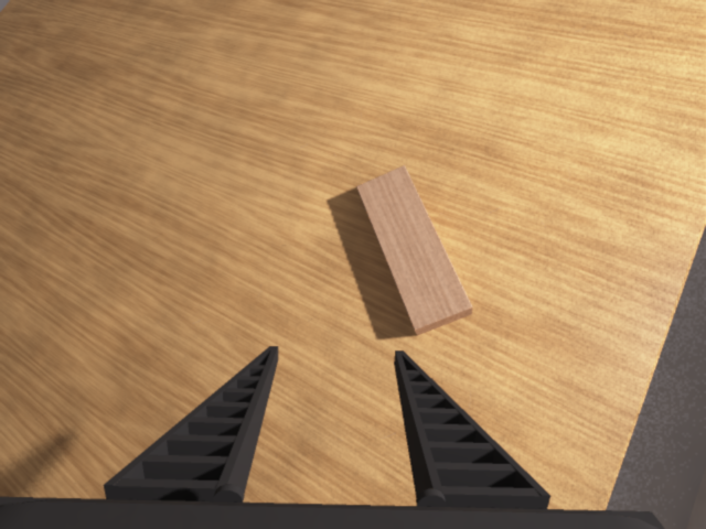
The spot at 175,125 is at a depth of 16.4 inches.
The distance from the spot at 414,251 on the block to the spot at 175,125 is 11.7 inches.
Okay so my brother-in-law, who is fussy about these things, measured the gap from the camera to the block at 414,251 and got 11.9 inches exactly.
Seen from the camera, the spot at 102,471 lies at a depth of 13.1 inches.
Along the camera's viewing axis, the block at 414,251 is 11.9 inches out.
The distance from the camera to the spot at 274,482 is 11.6 inches.
